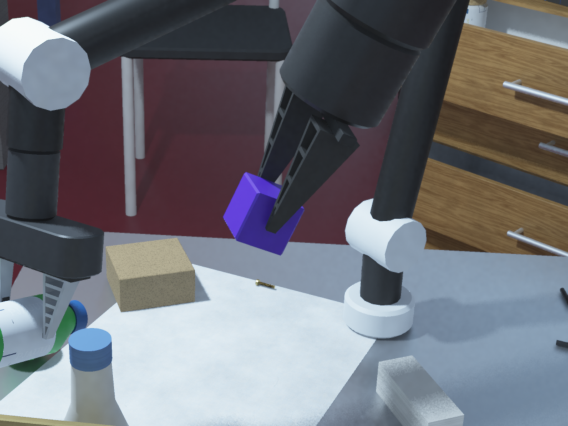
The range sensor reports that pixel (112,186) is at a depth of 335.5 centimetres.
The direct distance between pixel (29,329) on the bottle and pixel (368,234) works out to 46 centimetres.
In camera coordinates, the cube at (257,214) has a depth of 72.4 centimetres.
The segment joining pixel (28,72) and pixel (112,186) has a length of 242 centimetres.
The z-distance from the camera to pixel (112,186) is 335.5 centimetres.
